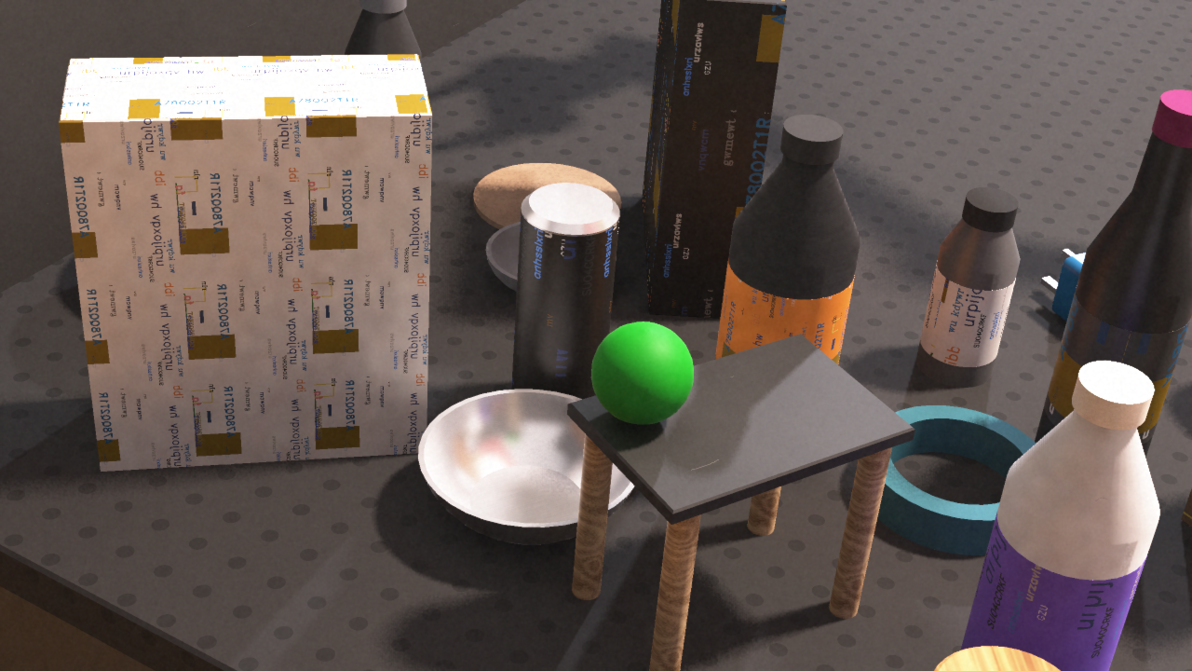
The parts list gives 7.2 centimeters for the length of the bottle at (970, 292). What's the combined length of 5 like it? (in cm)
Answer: It works out to 36 centimeters.
